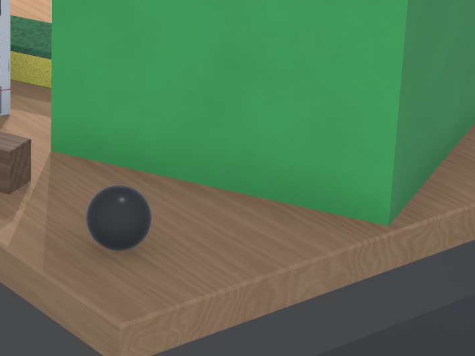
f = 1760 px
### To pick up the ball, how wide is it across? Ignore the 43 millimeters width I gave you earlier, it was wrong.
42 millimeters

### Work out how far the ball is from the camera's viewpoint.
1120 millimeters

